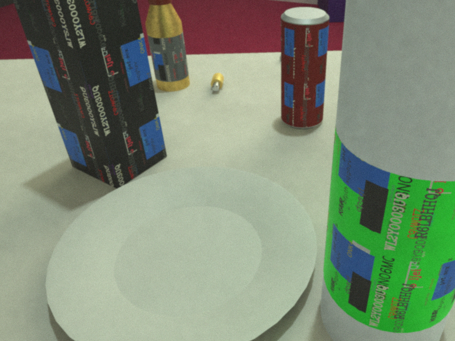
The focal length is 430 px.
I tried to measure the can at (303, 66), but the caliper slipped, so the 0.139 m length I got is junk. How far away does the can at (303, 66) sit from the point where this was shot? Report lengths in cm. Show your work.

Physical size ≈ 13.8 cm
Edge pixels: (304, 7), (304, 129)
Size in the image = 129 - 7 = 122 px
Distance from the camera = focal length * physical size / size in the image = 430 * 13.8 / 122 = 48.6 cm
